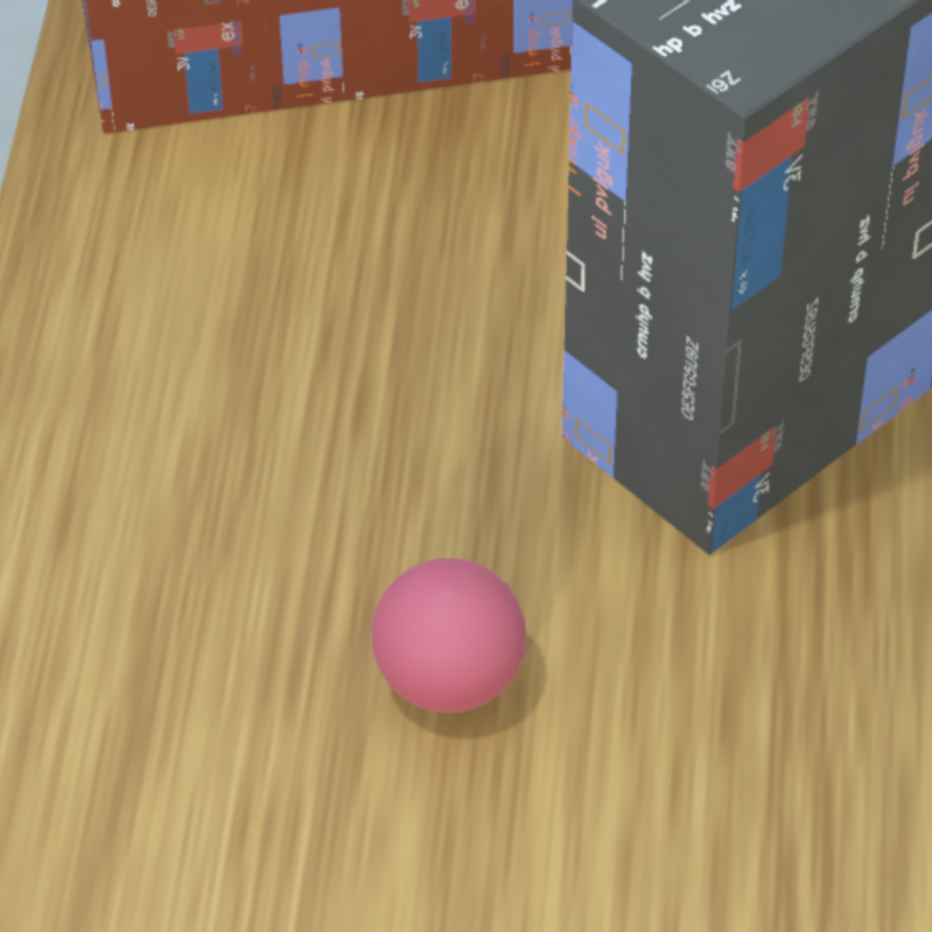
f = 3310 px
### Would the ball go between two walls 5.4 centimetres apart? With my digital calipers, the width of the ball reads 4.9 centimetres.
yes

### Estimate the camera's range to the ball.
106 centimetres

